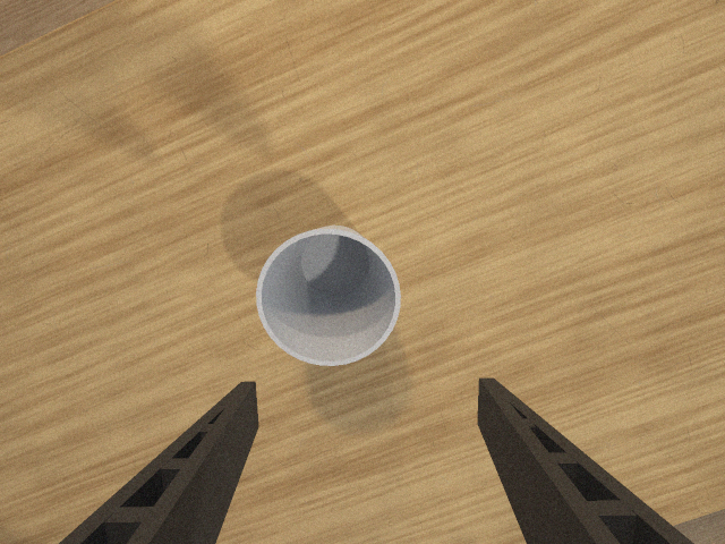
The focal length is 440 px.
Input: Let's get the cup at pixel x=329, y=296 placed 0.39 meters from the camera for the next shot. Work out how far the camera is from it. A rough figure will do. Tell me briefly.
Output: Measured from the camera, the cup at pixel x=329, y=296 is 0.34 meters away.
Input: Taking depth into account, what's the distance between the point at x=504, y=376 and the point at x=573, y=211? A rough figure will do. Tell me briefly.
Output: The straight-line distance between the point at x=504, y=376 and the point at x=573, y=211 is 0.14 meters.
